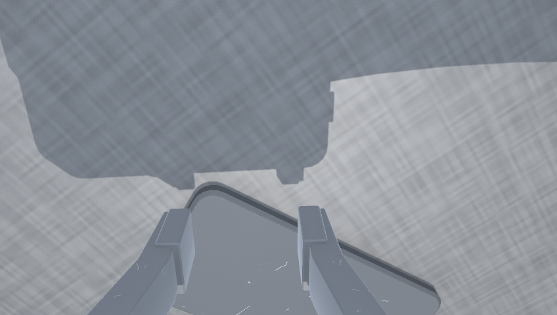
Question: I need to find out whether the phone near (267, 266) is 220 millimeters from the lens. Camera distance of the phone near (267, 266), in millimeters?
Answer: 204

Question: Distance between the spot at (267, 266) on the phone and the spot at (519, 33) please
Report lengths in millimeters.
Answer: 154

